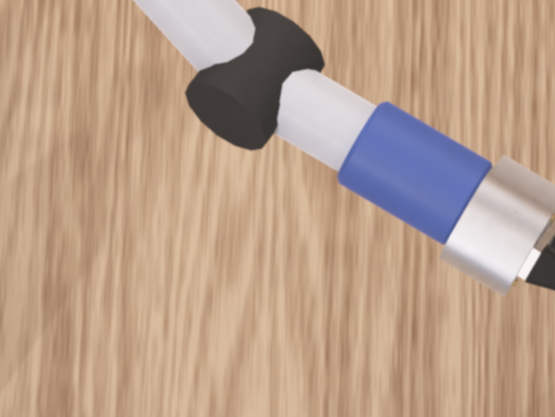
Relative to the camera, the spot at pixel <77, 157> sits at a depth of 10 ft.
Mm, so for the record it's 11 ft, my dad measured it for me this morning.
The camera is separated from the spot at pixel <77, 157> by 11 ft.
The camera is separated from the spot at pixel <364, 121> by 9 ft.
